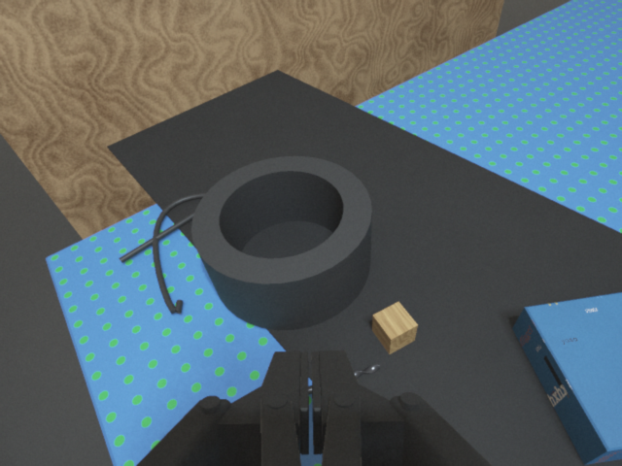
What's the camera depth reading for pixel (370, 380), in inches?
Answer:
Pixel (370, 380) sits about 8.3in away.
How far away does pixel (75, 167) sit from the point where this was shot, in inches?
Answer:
22.1in, roughly.
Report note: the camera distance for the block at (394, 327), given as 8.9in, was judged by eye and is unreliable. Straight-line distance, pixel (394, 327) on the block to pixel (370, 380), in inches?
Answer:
About 1.2in, straight-line.
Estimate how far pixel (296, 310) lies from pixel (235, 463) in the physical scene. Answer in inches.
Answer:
Straight line: 5.2in.
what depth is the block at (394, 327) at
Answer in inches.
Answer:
The camera is 8.3in from the block at (394, 327).
